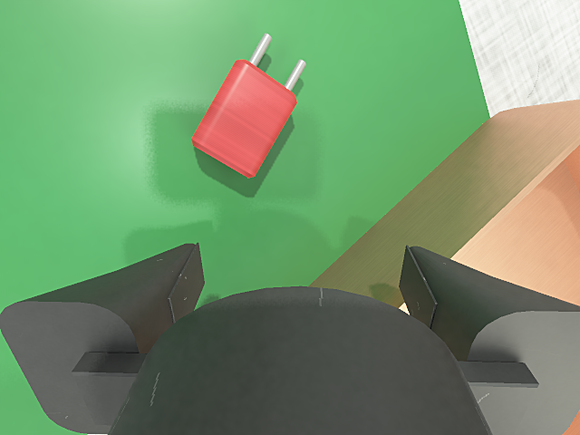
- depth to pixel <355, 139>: 18.4 centimetres
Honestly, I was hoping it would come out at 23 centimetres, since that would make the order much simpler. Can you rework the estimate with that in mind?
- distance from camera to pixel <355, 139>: 18.4 centimetres
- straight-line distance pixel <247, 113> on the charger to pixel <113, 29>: 6.7 centimetres
